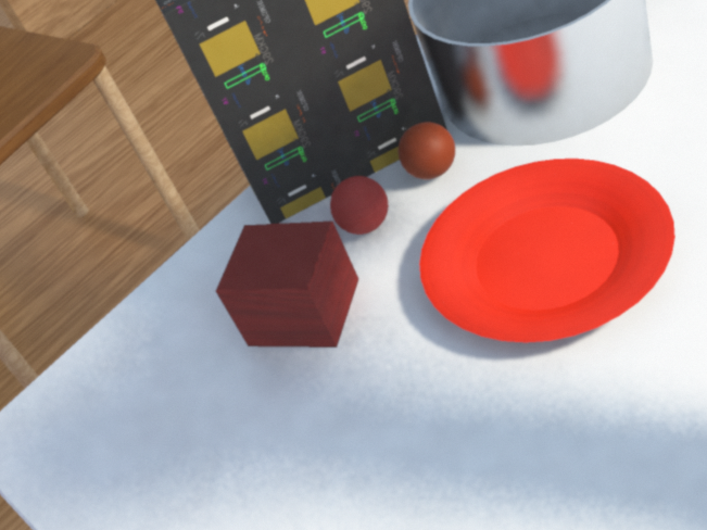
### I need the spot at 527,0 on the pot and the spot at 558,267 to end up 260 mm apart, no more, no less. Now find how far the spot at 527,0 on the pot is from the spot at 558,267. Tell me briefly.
294 mm

